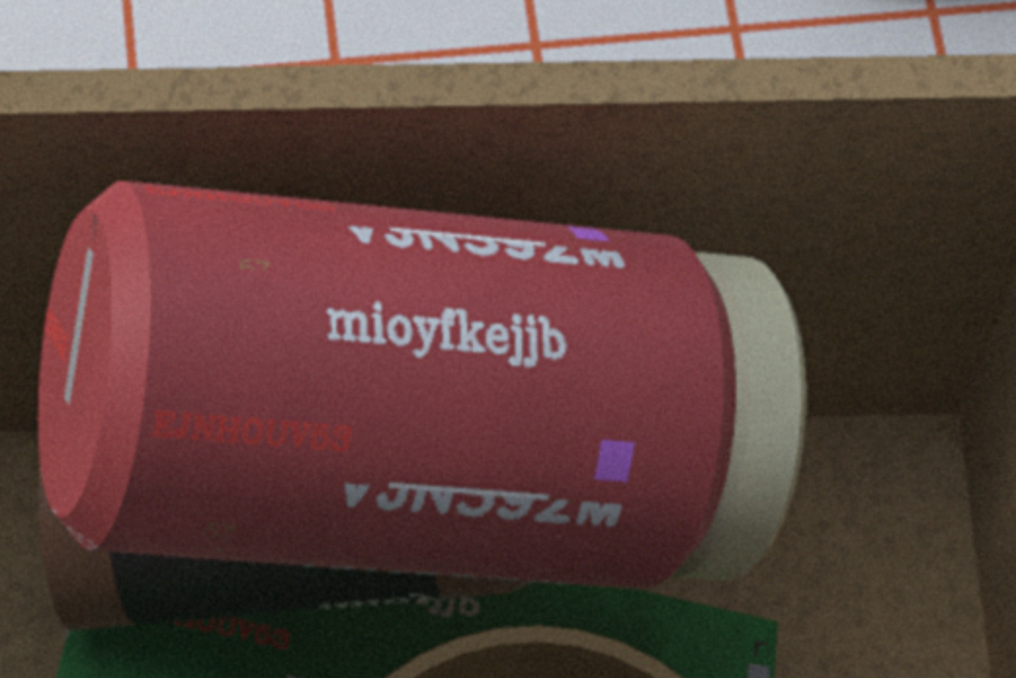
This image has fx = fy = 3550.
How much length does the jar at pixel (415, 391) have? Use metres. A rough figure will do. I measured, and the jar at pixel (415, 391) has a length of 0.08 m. 0.08 m
